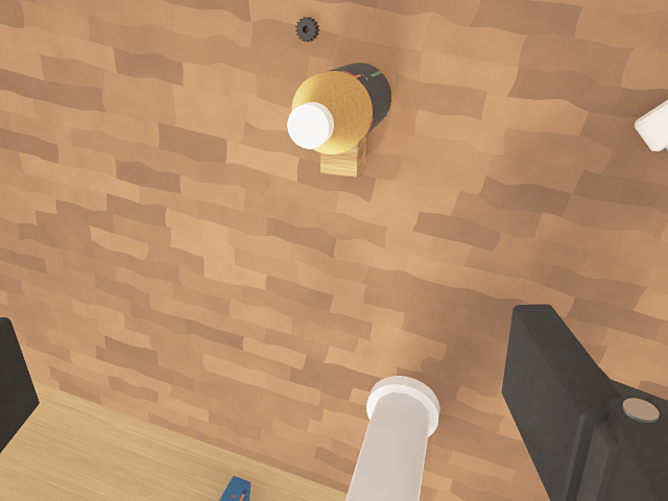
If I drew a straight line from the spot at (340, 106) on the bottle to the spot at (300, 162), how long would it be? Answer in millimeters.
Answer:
181 mm.
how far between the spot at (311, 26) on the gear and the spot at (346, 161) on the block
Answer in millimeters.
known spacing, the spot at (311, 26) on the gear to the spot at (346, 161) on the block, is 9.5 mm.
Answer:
Roughly 129 mm. The 9.5 mm figure must have the wrong number or unit.
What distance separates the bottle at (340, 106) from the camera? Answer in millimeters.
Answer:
358 mm.
